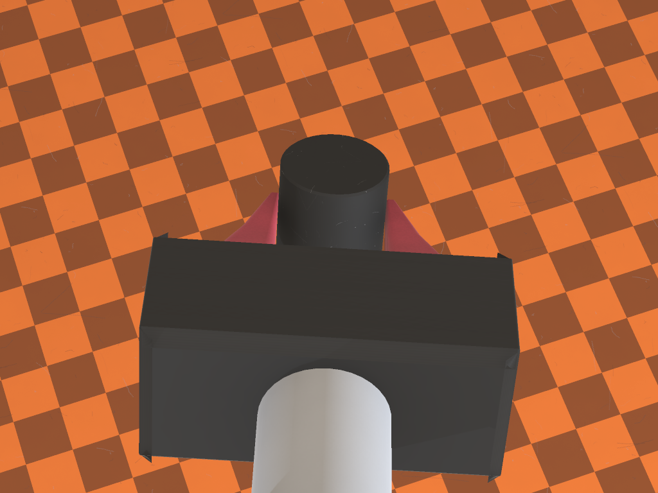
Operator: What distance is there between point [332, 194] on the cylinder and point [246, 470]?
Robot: Roughly 102.2 centimeters.
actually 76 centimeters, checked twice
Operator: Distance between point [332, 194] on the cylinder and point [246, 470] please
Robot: I get 76 centimeters.
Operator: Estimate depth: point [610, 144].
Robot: That's 139.6 centimeters.
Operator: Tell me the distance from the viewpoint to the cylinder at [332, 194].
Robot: The depth is 54.4 centimeters.
